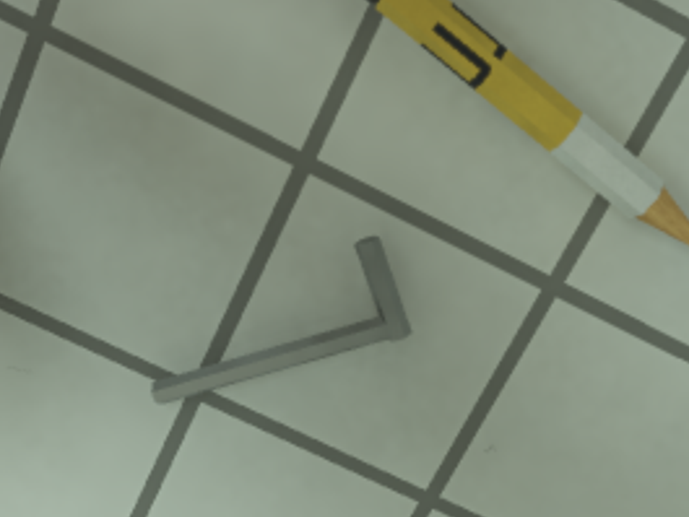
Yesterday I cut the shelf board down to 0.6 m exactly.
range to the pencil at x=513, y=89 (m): 0.178
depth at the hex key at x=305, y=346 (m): 0.202
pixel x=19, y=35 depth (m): 0.196
